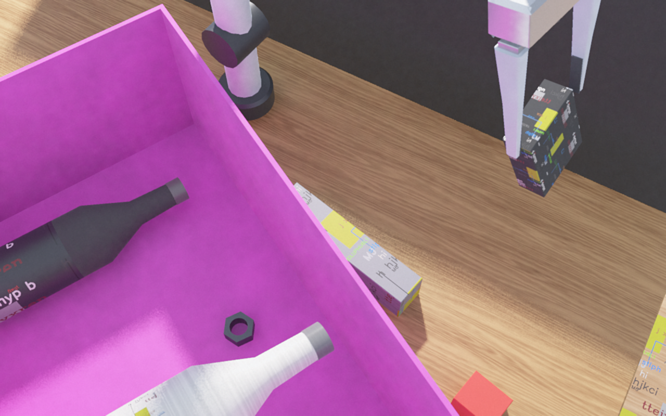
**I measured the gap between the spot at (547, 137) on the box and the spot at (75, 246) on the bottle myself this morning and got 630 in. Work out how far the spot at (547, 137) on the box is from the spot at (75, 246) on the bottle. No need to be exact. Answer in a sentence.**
I think there's been a mix-up: it looks like 21 in, not 630 in.

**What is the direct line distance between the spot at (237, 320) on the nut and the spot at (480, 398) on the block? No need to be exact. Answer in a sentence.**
I'd say 11 in.

